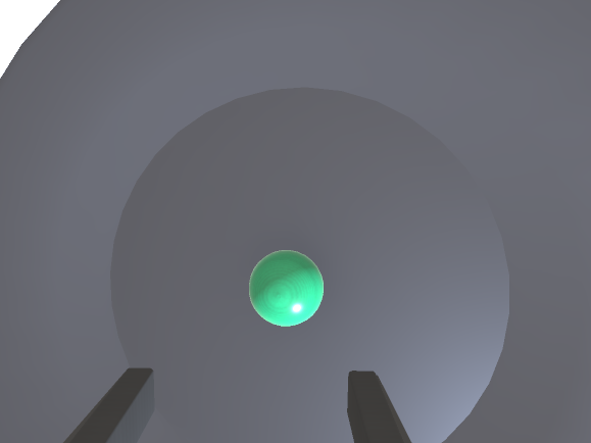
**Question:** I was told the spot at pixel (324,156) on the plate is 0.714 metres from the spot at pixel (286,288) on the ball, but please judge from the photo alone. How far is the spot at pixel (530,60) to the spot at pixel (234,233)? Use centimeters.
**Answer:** 11.2

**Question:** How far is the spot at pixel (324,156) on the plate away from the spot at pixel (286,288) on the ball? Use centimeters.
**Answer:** 5

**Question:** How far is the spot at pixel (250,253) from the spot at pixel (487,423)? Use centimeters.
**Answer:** 10

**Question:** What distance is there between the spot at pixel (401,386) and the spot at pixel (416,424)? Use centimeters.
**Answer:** 1.4

